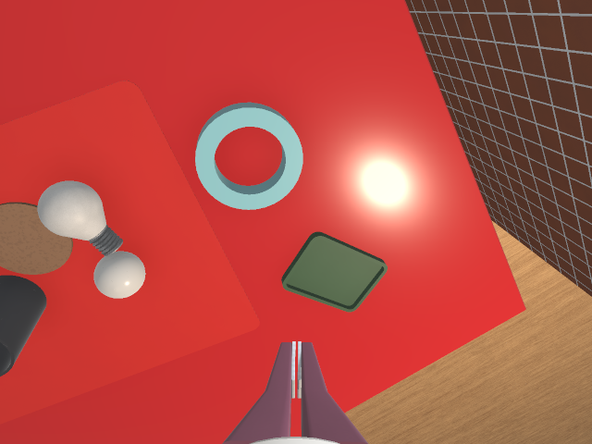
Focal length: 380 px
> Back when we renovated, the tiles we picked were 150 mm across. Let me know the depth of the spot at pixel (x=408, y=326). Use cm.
61.2 cm.
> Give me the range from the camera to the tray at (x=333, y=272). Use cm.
52.3 cm.
